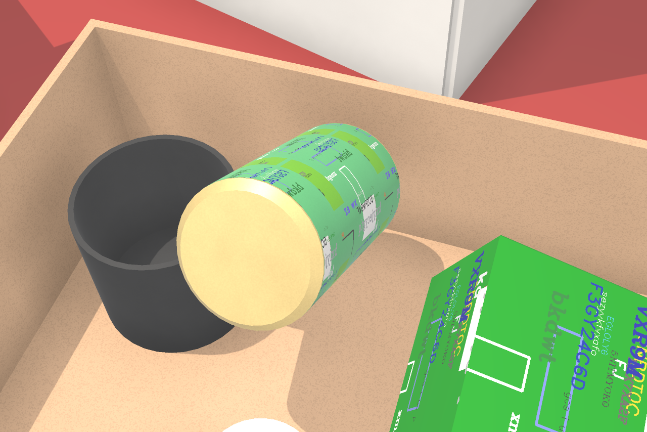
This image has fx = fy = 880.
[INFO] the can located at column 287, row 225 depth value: 344 mm
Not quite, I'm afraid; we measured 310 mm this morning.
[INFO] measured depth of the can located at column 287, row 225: 310 mm
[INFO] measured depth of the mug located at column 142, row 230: 475 mm
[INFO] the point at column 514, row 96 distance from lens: 544 mm
